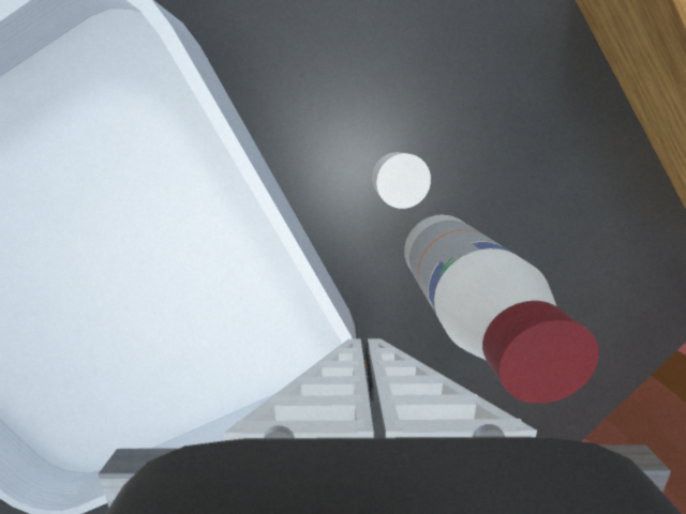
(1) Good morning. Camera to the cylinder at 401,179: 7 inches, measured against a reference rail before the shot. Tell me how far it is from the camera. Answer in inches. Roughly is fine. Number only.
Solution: 7
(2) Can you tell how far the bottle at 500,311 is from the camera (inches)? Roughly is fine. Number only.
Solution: 5
